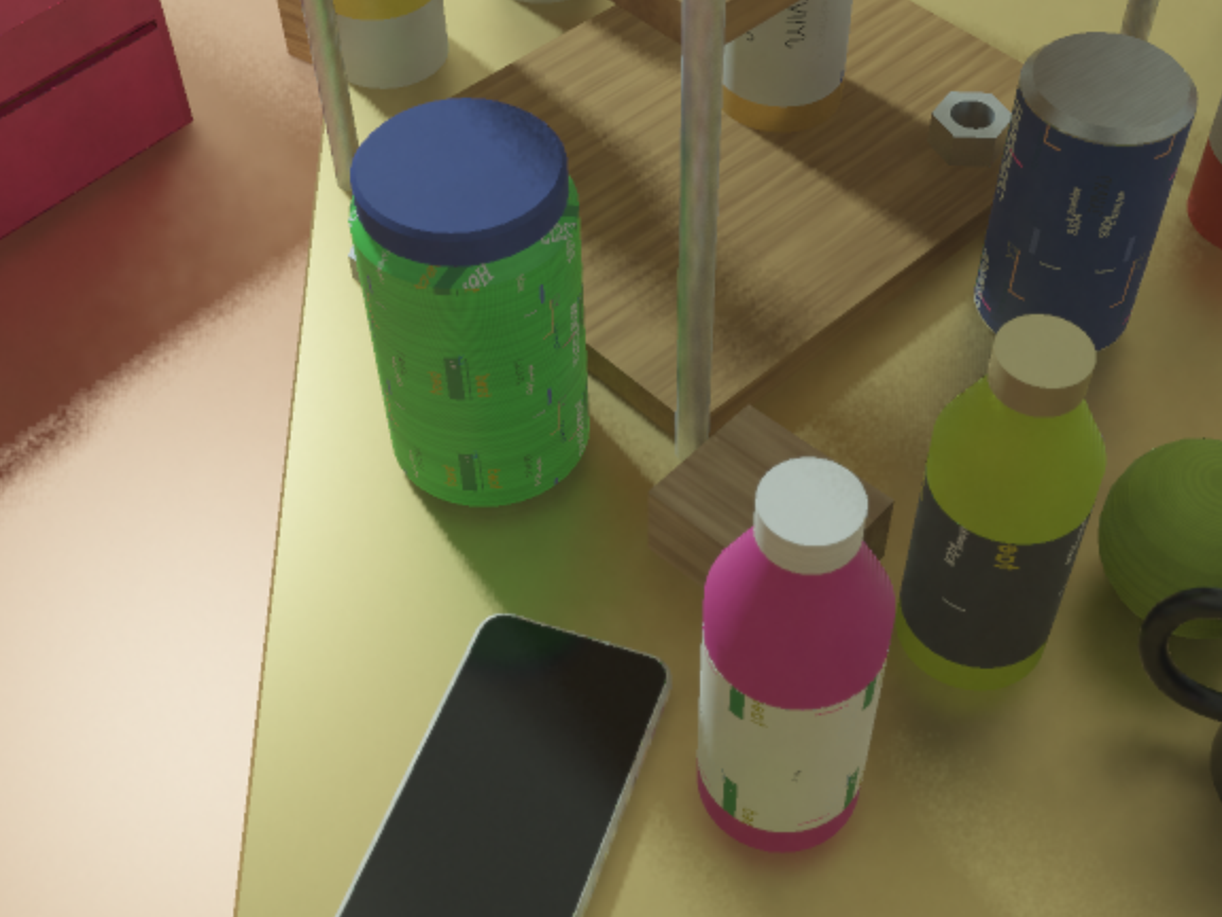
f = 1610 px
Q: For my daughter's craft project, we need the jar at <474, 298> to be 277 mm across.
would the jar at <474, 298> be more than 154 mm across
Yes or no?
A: no
